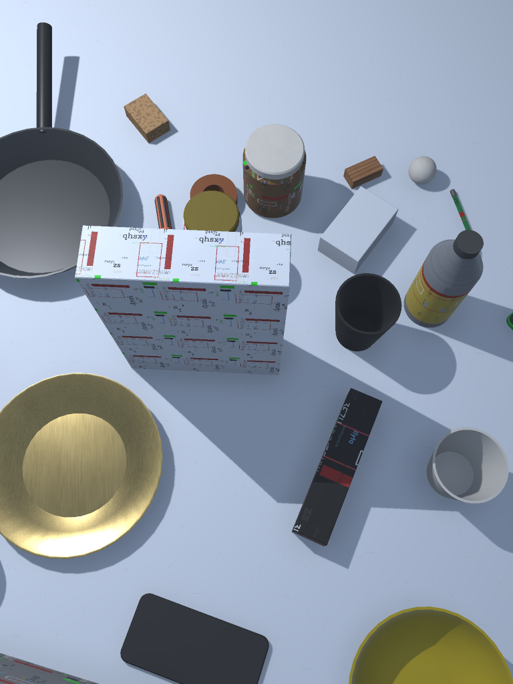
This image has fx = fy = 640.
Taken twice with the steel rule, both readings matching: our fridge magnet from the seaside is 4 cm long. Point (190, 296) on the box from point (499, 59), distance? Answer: 73.6 cm
